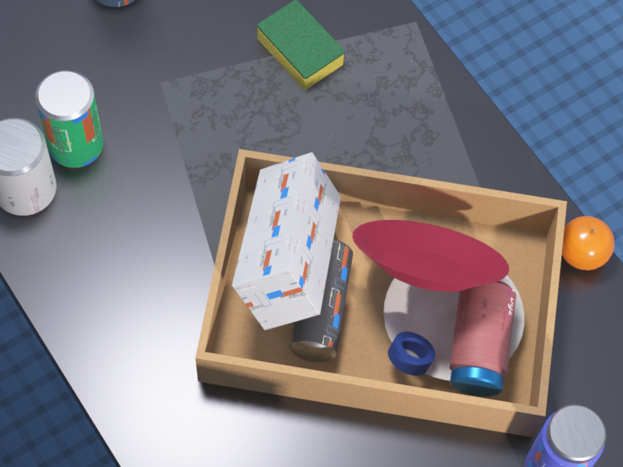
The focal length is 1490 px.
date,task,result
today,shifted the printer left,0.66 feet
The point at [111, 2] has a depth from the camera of 6 feet.
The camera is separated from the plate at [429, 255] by 6 feet.
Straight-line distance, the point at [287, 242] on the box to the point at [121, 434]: 1 foot.
